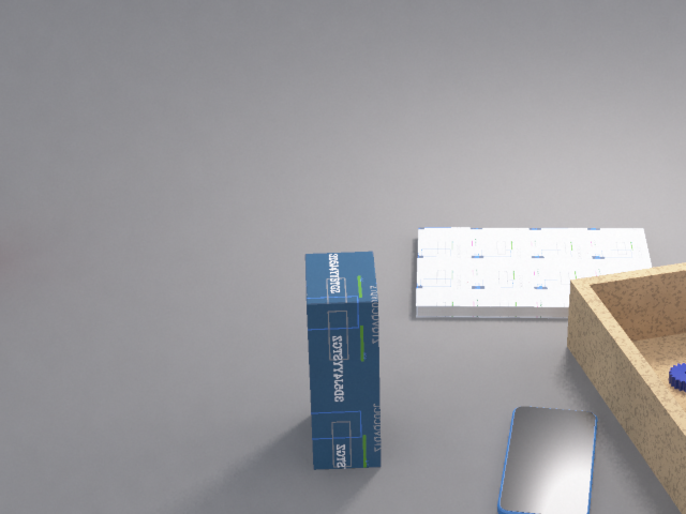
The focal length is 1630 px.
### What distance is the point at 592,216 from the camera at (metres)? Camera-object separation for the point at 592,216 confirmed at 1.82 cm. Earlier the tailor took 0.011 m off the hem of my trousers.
Roughly 1.82 m. The 1.82 cm figure must have the wrong number or unit.

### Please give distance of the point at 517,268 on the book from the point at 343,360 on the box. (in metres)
My estimate is 0.38 m.

